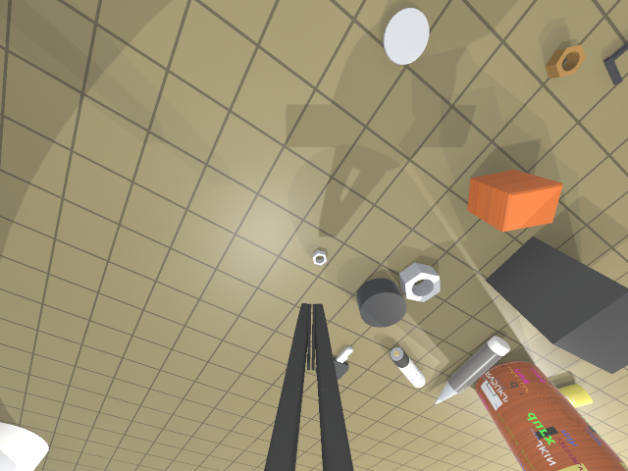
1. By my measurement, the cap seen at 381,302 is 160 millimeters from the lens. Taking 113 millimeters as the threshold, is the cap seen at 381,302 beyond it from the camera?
yes
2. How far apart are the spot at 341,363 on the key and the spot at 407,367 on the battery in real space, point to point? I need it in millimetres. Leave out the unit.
53
